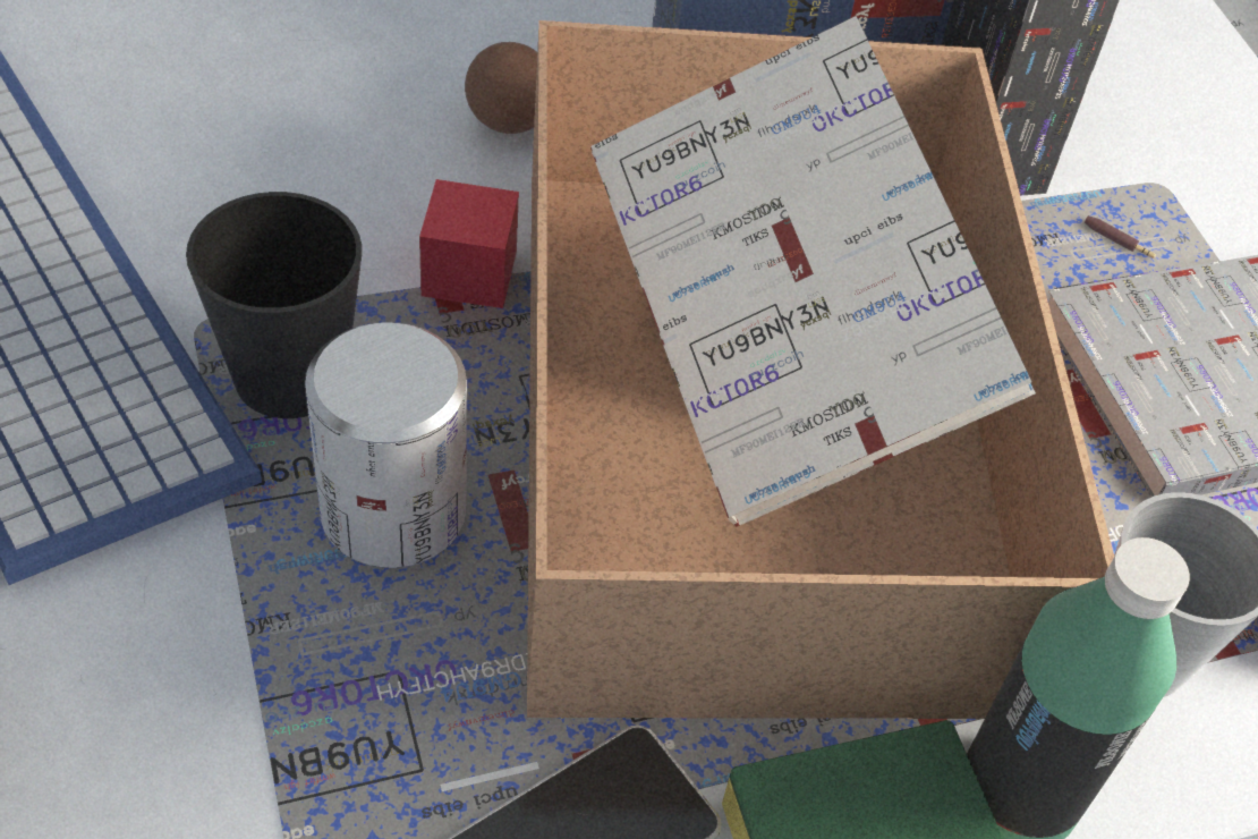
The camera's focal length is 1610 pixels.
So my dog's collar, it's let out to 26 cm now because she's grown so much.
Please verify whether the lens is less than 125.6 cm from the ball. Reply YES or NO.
YES

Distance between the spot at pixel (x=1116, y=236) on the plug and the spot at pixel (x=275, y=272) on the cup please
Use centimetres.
52.3 cm

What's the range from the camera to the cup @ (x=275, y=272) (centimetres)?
86.5 cm

